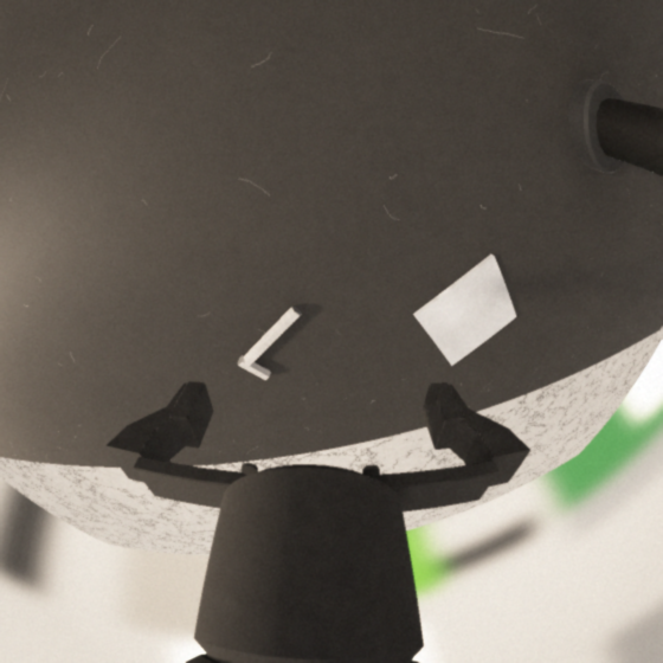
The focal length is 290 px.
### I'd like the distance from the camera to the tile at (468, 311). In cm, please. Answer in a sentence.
Its depth is about 23.9 cm.

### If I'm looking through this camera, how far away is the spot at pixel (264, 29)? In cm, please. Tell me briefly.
9.7 cm from the camera.

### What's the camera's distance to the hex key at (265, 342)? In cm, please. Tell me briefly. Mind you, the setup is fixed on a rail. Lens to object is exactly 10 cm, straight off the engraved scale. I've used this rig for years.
From what you told me, 10 cm.

